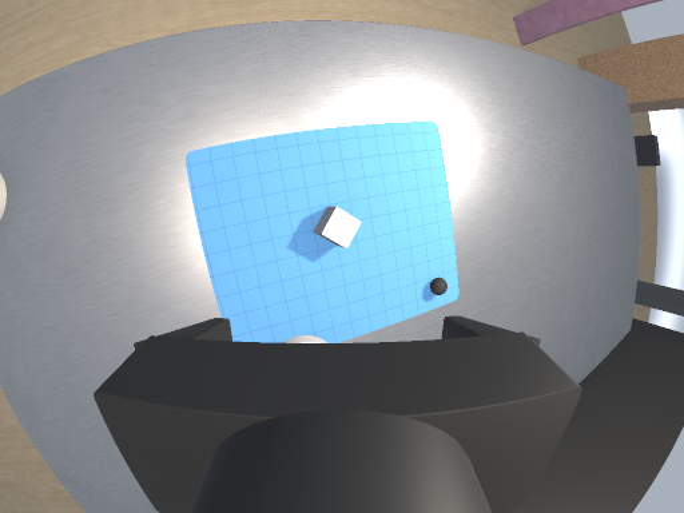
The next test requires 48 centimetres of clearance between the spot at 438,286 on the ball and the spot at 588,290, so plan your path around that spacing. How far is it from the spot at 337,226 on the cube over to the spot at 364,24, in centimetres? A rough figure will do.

about 32 centimetres

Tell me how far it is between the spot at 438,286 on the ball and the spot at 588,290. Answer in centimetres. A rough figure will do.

about 59 centimetres

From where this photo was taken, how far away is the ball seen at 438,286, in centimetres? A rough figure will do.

about 48 centimetres

